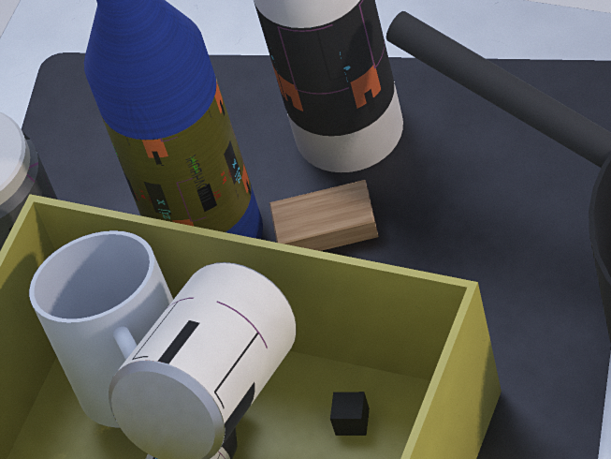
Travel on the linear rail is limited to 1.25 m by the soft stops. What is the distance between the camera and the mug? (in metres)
~1.54 m
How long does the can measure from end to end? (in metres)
~0.13 m
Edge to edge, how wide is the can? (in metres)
~0.07 m
